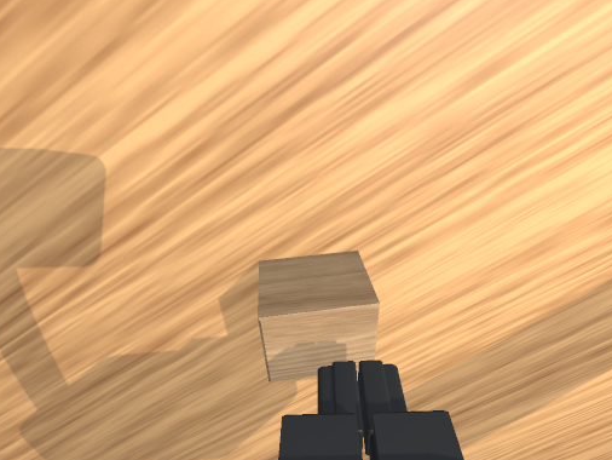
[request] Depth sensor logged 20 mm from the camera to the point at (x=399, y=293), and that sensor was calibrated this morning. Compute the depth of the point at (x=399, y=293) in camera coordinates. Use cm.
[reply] It looks closer to 19.9 centimeters, so I'd double-check that 20 mm.
